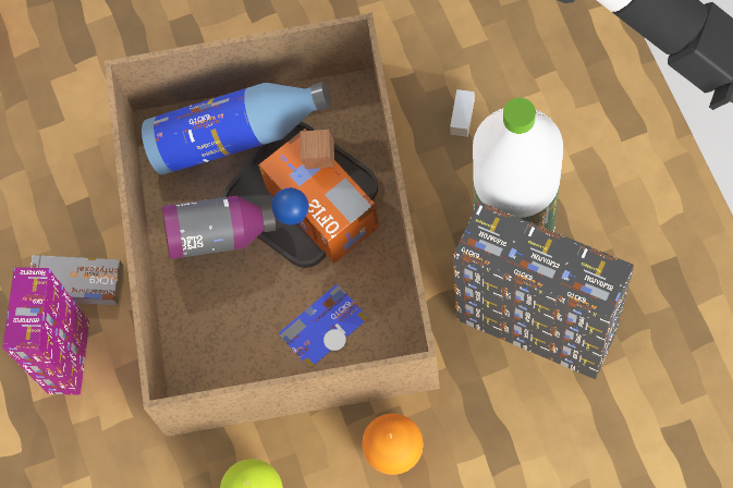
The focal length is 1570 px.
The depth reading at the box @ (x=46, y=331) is 5 ft.
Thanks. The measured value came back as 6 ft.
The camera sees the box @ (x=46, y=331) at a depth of 6 ft.
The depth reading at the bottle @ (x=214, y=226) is 6 ft.
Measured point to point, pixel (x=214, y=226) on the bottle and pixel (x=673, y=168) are 2 ft apart.
